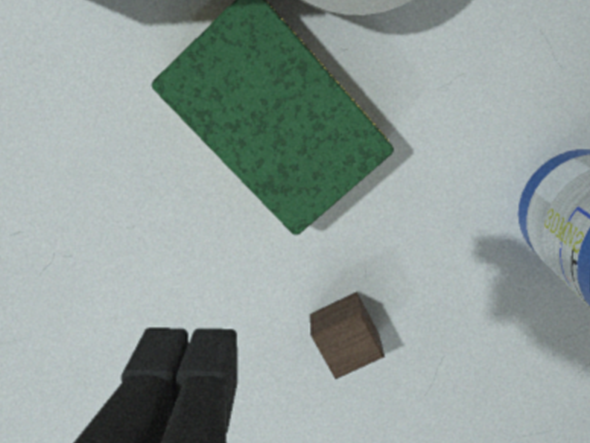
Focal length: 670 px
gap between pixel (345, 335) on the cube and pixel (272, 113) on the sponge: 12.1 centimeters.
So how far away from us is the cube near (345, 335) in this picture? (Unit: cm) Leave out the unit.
35.2

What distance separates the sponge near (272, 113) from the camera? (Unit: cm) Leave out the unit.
31.9

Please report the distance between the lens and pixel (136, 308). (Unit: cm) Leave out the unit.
38

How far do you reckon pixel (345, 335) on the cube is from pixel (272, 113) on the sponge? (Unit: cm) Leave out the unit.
12.1

